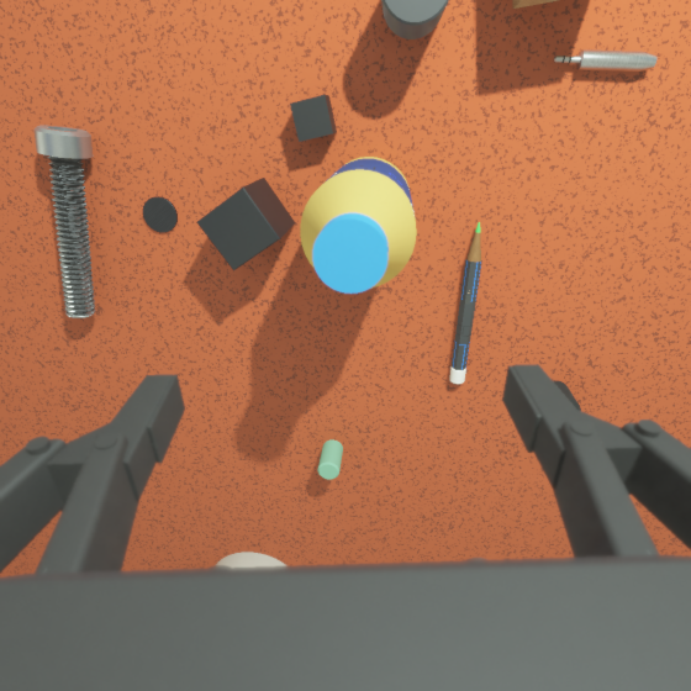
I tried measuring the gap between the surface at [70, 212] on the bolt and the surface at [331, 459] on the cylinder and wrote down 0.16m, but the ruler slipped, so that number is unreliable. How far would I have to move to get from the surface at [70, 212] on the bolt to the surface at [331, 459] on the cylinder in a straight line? 0.249m.
